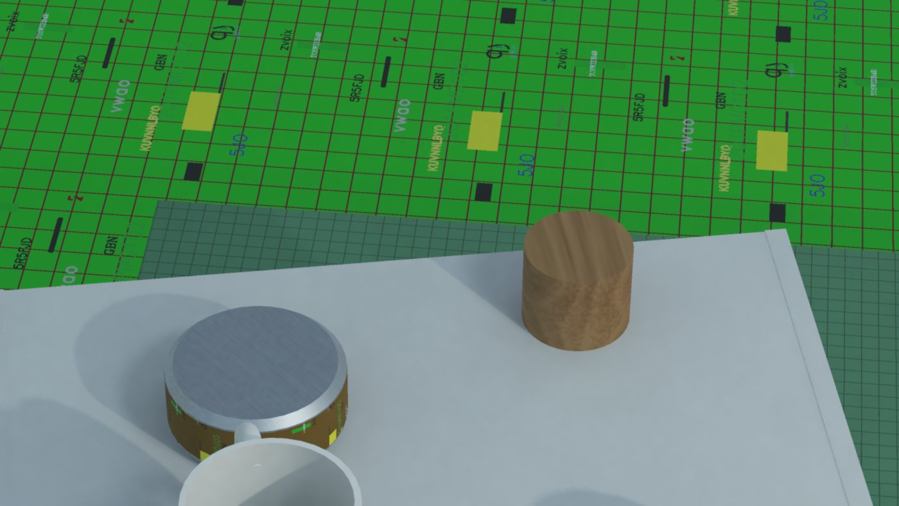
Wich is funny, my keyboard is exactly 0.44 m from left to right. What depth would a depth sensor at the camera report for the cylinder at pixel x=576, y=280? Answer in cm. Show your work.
Real size ≈ 5.2 cm
Edge pixels: (523, 278), (631, 282)
Size in pixels = √((631 - 523)² + (282 - 278)²) = 108 px
Focal length ≈ 3180 px
Distance = focal length · real size / size in pixels = 3180 · 5.2 / 108 = 153.1 cm
